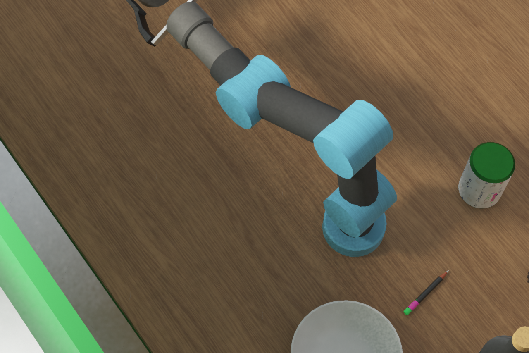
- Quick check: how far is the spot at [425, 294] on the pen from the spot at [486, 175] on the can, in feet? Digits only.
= 0.7
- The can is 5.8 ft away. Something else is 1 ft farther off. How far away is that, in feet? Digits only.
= 6.8
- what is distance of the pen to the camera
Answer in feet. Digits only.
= 5.9
